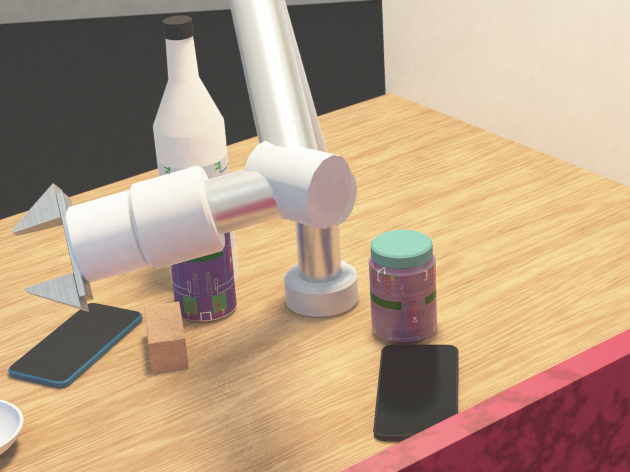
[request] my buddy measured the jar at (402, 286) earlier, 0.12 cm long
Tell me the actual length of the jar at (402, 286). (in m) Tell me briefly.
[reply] 0.12 cm can't be right. It looks like about 0.12 meters.
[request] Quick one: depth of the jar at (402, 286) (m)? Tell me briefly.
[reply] Estimated at 1.36 meters.
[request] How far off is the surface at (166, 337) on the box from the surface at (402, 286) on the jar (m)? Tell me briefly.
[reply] 0.24 meters or so.
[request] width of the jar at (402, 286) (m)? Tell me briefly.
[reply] Around 0.07 meters across.
